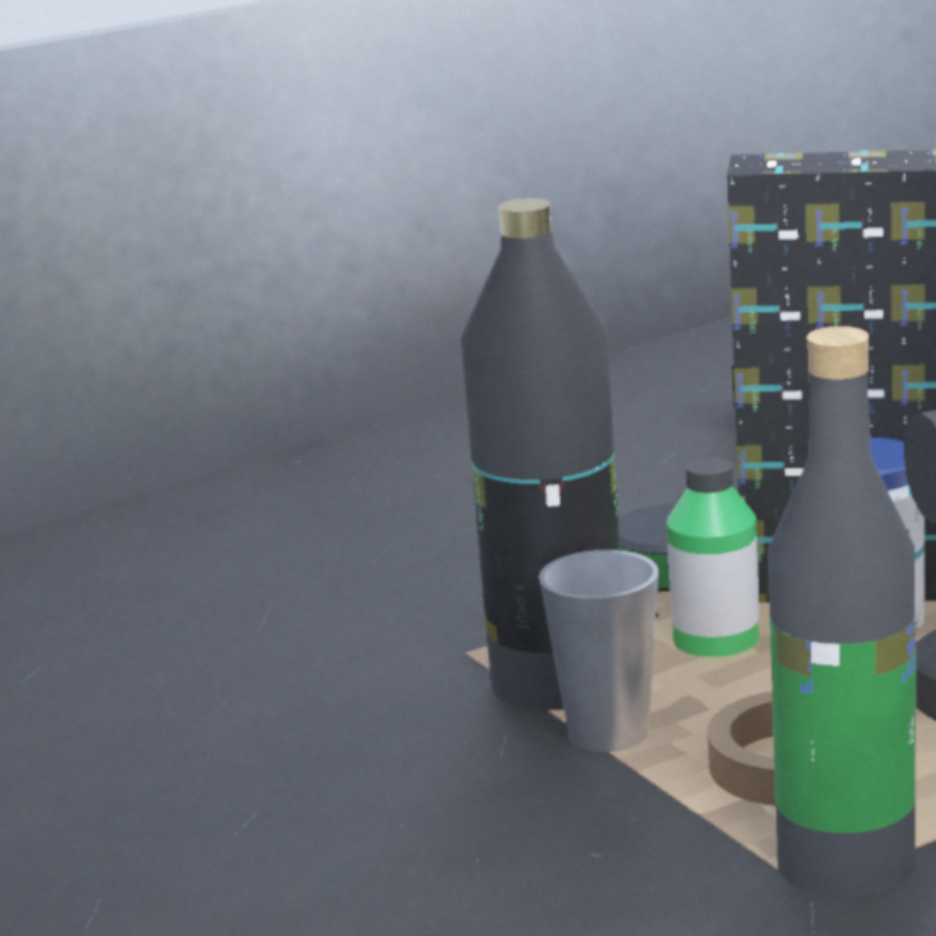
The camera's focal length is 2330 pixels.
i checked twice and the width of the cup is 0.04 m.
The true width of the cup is 0.04 m.
